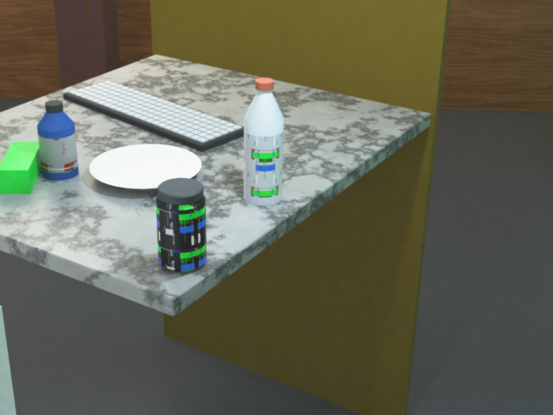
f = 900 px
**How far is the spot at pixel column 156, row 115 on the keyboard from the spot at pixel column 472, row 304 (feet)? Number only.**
4.7

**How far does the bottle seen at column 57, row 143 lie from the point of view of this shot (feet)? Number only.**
5.1

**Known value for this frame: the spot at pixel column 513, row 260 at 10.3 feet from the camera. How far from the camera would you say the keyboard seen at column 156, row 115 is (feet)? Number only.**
6.1

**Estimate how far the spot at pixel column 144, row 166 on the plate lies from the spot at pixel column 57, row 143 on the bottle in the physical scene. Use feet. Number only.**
0.5

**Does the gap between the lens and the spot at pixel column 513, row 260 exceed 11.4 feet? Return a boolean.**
False

